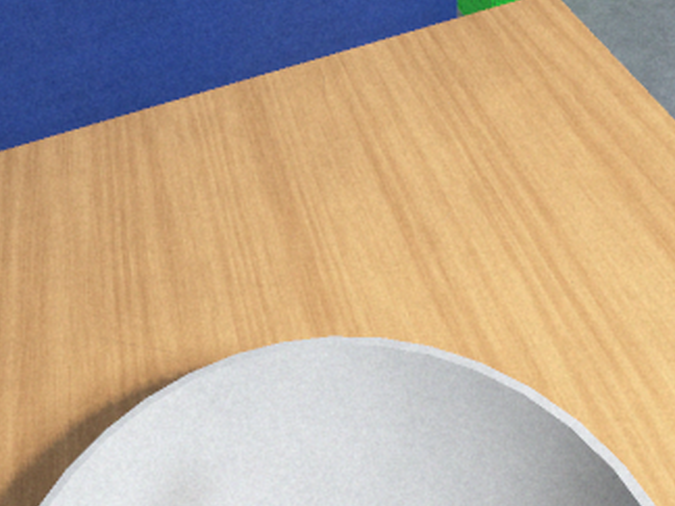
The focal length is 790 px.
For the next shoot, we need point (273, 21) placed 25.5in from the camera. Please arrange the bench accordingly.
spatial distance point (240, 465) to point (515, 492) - 3.4in
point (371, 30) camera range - 26.3in
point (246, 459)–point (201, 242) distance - 5.2in
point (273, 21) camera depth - 25.1in
